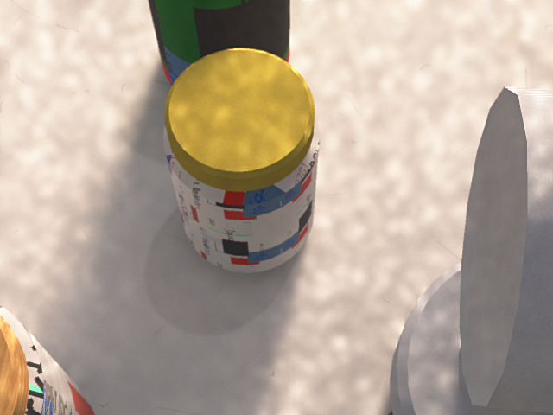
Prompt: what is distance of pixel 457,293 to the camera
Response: Approximately 38 centimeters

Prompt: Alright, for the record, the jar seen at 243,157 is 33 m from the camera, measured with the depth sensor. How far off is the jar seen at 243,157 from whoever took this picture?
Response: Roughly 33.4 centimeters. The 33 m figure must have the wrong number or unit.

